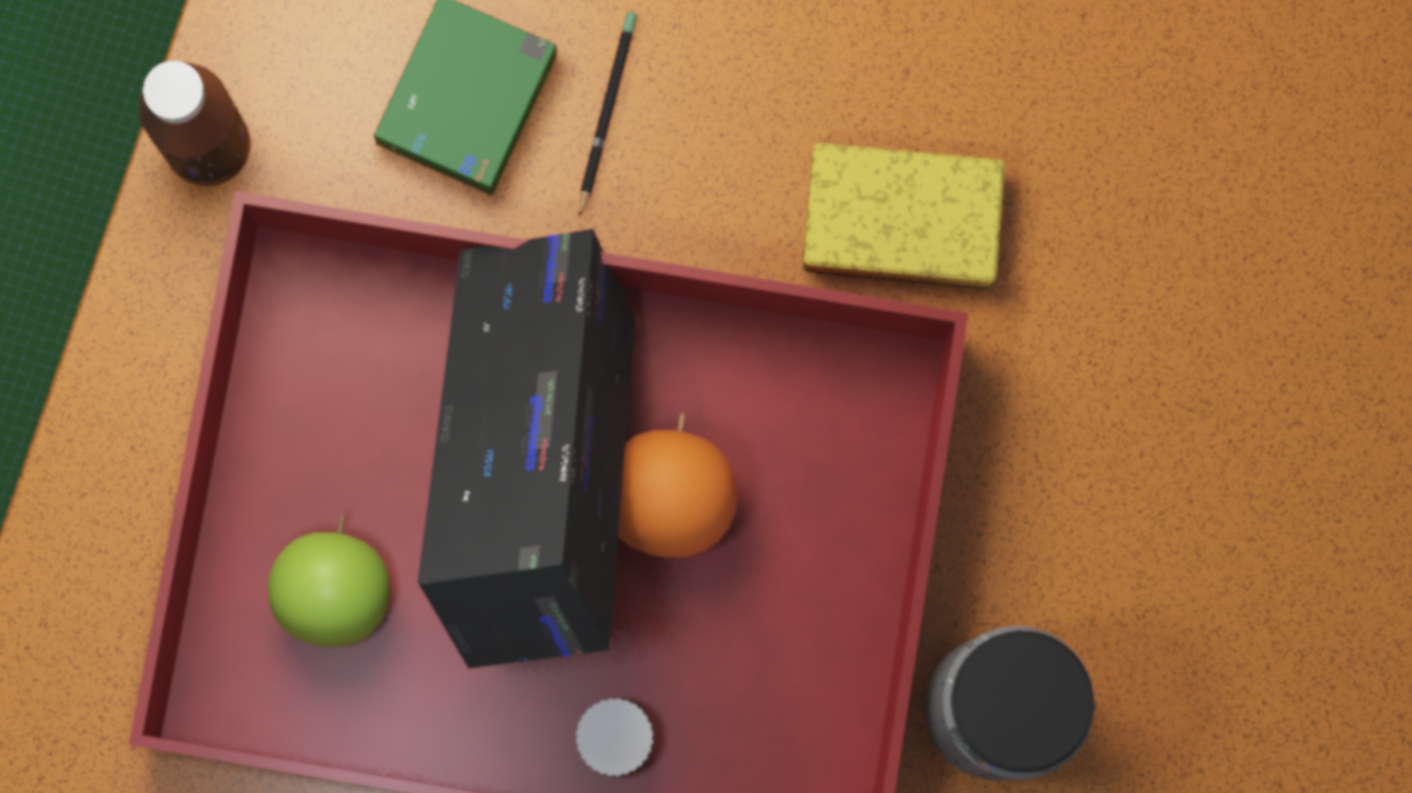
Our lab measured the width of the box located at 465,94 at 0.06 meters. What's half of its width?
That would be 0.03 meters.
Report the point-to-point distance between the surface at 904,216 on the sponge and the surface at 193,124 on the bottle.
It comes to 0.32 meters.
